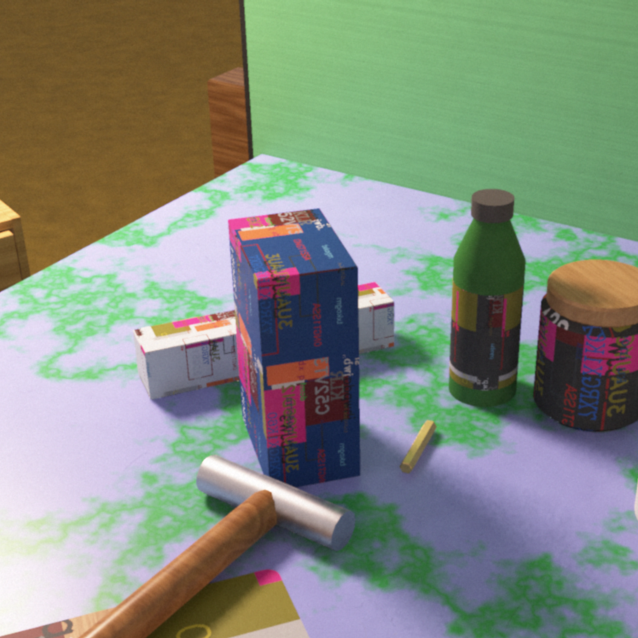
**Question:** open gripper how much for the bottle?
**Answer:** ~5 centimetres

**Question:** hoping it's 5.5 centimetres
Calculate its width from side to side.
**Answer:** ~5 centimetres

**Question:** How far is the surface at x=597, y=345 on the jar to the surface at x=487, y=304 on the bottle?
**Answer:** ~8.3 centimetres

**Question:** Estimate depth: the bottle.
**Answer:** ~83 centimetres

